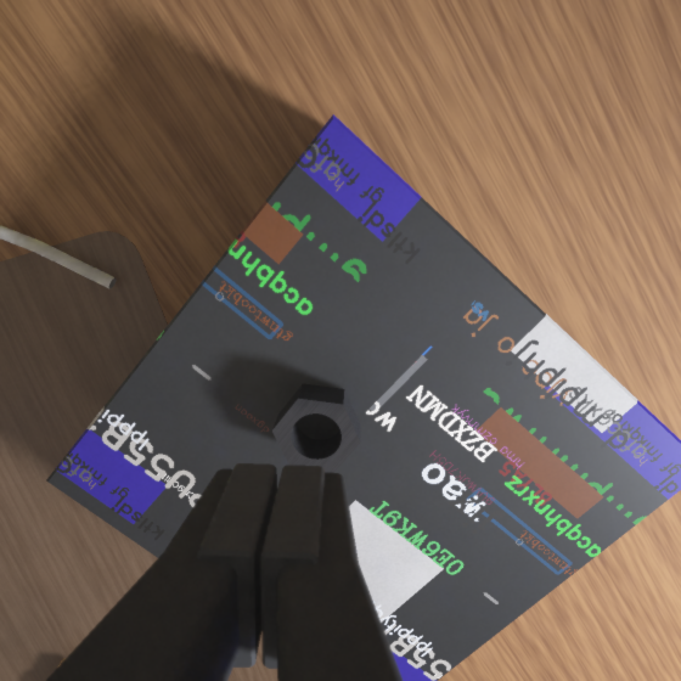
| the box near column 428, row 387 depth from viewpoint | 125 mm |
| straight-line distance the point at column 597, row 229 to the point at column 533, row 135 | 35 mm |
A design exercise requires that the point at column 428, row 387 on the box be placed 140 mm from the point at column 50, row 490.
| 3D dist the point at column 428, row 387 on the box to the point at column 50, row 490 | 149 mm |
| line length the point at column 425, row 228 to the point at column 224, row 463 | 83 mm |
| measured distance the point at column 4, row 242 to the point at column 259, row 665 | 189 mm |
